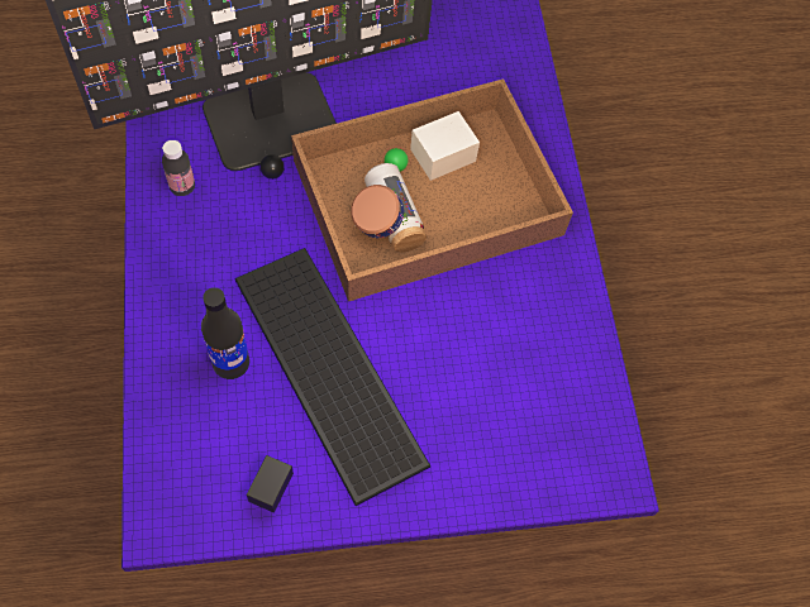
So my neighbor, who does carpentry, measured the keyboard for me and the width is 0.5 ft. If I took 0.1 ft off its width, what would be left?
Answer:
0.4 ft
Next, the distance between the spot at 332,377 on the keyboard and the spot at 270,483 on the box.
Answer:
About 0.8 ft
